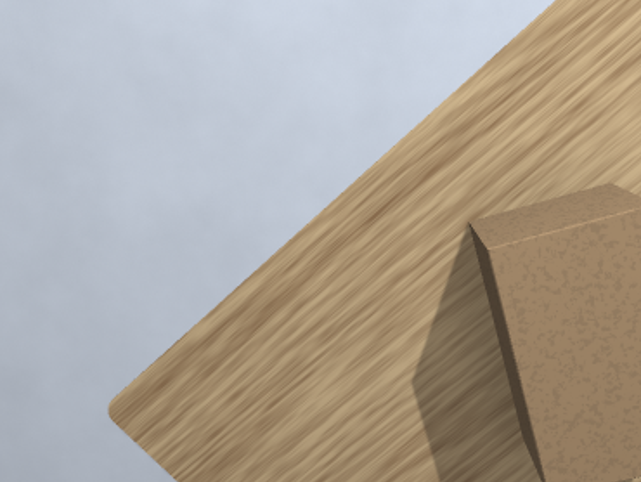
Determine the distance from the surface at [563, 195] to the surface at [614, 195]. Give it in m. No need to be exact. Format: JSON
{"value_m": 0.04}

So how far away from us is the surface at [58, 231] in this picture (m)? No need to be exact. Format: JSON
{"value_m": 0.48}

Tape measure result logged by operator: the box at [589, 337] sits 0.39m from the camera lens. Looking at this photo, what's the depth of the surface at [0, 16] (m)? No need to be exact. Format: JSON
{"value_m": 0.44}

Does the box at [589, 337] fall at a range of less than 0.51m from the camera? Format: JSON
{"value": true}

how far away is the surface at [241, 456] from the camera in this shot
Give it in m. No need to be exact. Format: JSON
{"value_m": 0.5}

